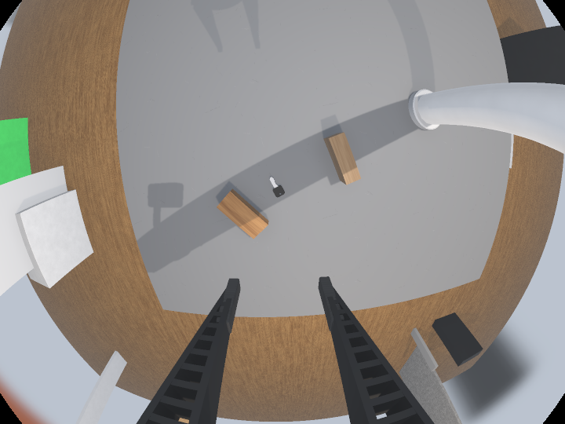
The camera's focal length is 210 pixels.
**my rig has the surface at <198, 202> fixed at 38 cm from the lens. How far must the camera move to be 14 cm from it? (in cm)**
24 cm

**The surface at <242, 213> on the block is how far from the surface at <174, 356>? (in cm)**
215.2 cm

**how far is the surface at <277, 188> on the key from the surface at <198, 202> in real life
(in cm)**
15.5 cm

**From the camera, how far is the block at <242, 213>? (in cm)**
36.8 cm

